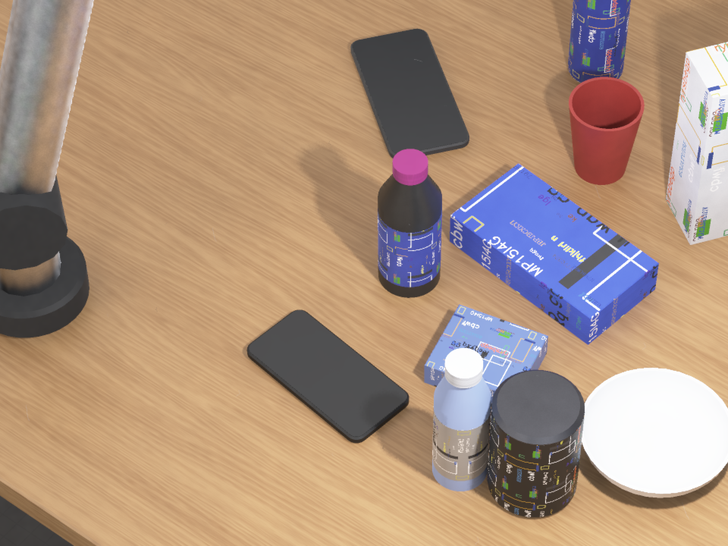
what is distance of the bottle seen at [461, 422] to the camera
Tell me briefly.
The bottle seen at [461, 422] sits 6 feet from the camera.
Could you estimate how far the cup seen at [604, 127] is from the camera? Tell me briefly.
The camera is separated from the cup seen at [604, 127] by 7 feet.
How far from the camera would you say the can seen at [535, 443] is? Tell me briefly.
The can seen at [535, 443] has a depth from the camera of 5.9 feet.
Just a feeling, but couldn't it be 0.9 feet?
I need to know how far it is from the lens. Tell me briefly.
The can seen at [535, 443] has a depth from the camera of 5.9 feet.
